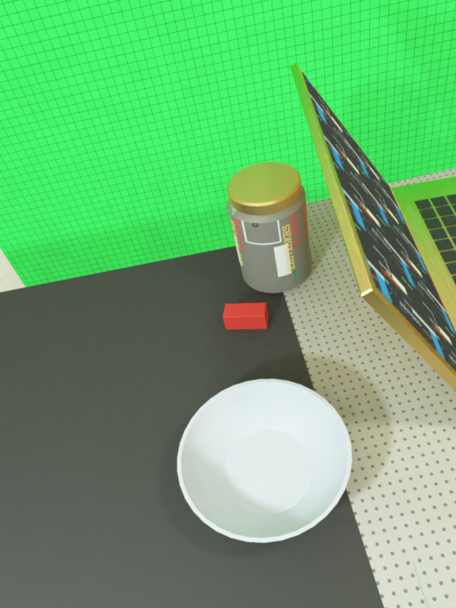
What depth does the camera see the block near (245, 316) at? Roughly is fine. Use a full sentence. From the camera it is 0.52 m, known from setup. The z-distance from the camera to the block near (245, 316) is 0.52 m.
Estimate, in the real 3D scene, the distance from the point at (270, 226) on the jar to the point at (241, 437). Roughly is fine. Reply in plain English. Straight-line distance, the point at (270, 226) on the jar to the point at (241, 437): 0.19 m.
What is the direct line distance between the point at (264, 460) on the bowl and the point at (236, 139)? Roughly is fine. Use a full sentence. In the real scene, the point at (264, 460) on the bowl and the point at (236, 139) are separated by 0.63 m, point to point.
